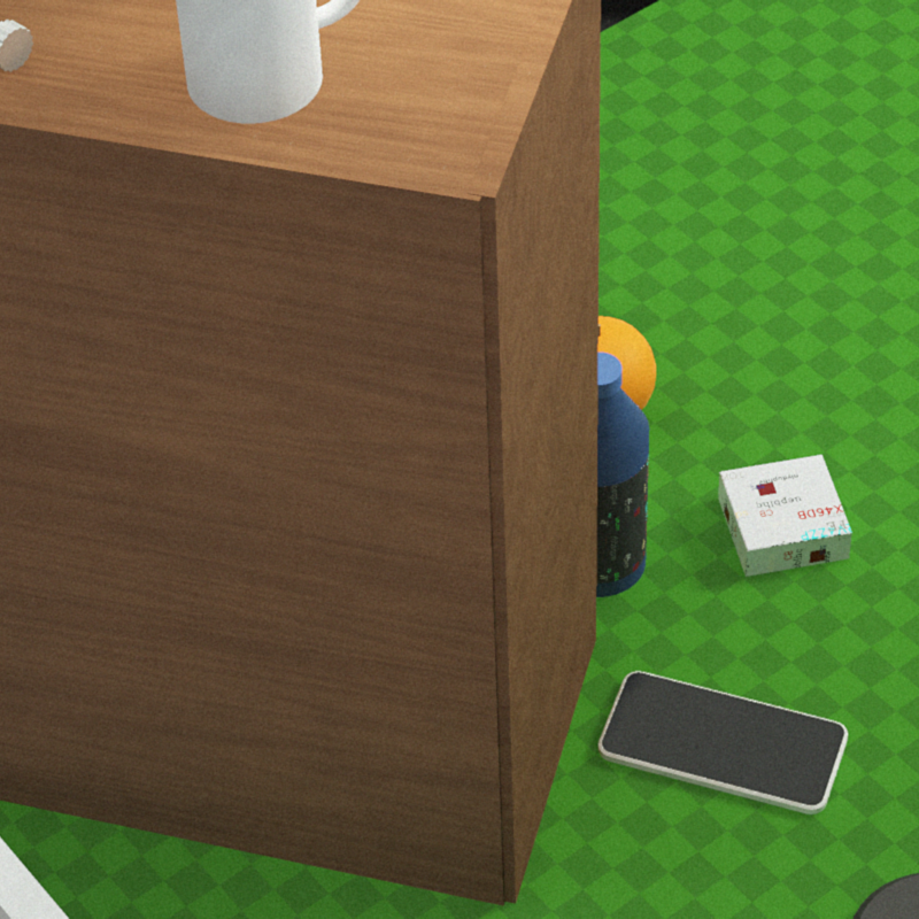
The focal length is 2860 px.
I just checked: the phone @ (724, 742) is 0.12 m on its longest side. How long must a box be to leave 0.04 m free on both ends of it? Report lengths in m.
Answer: 0.2 m
